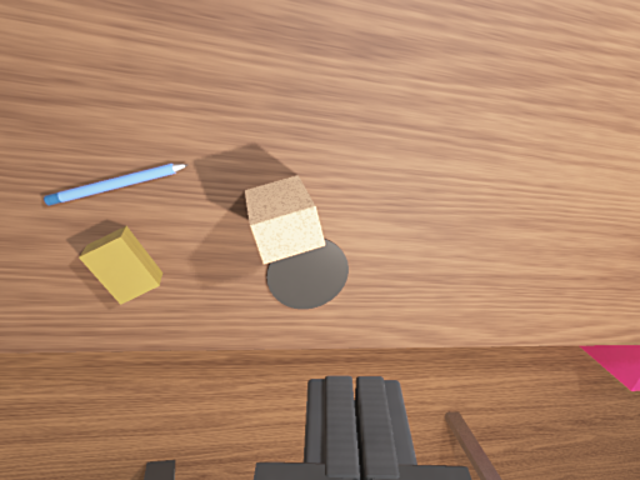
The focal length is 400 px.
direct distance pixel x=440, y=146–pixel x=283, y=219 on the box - 8.8 inches
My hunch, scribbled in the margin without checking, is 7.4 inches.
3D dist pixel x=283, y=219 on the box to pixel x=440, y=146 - 8.8 inches
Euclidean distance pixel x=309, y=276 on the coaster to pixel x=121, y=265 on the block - 8.3 inches
